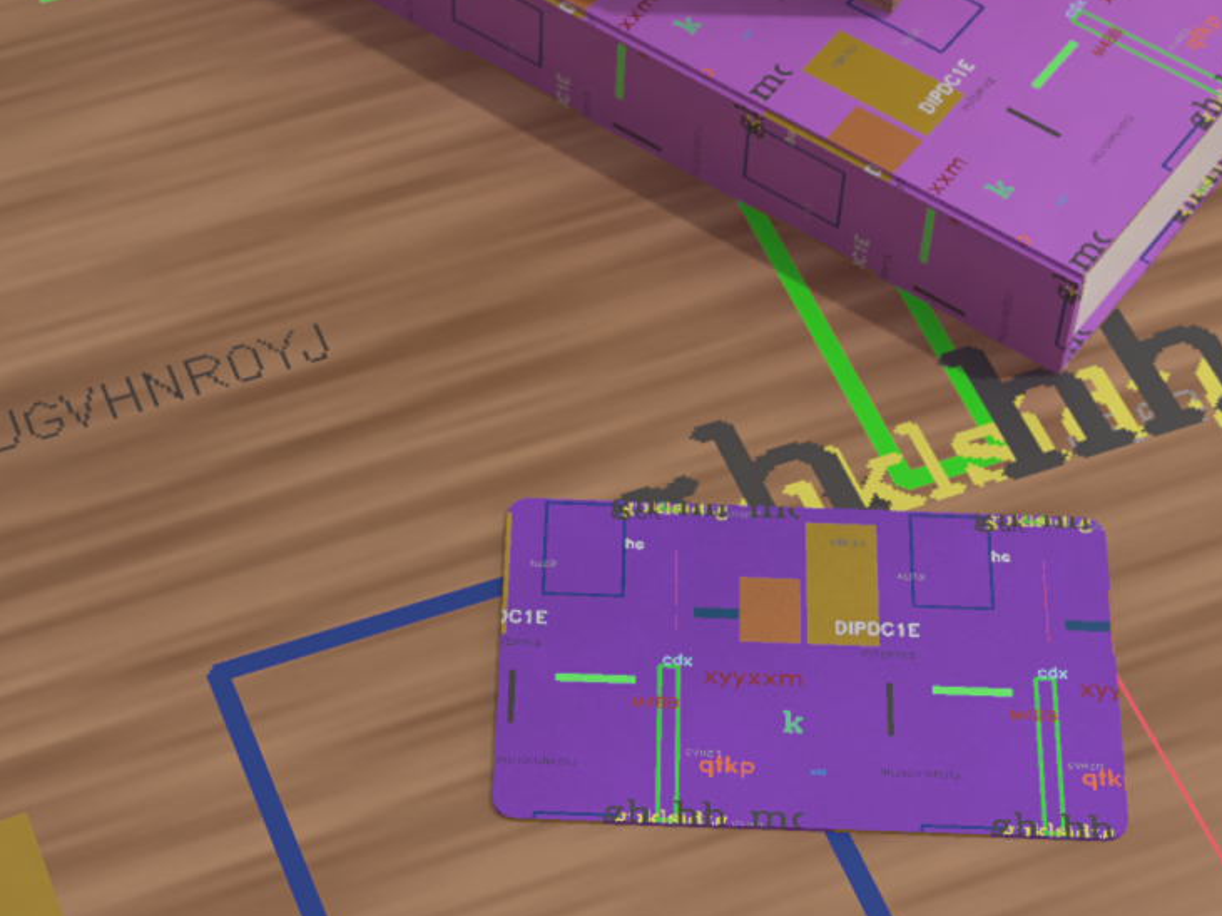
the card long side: 86 mm
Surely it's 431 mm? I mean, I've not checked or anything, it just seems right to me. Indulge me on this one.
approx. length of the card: 86 mm
